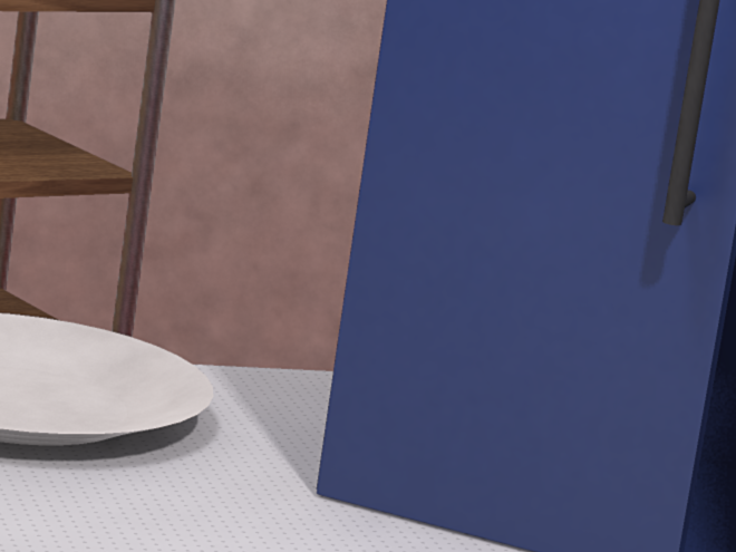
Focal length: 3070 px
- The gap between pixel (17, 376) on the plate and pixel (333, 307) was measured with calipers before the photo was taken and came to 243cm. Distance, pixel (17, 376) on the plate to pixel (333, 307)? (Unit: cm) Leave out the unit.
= 243
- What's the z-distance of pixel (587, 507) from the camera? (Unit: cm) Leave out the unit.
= 180
